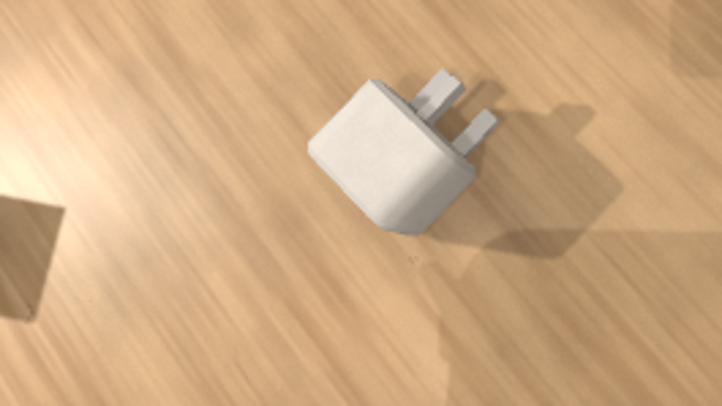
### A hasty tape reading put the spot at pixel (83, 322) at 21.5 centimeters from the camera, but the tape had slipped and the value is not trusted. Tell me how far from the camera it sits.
approx. 32.5 centimeters

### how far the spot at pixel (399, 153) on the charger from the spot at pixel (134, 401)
approx. 14.3 centimeters

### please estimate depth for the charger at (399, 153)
approx. 24.3 centimeters

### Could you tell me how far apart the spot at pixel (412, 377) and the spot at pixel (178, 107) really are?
approx. 14 centimeters

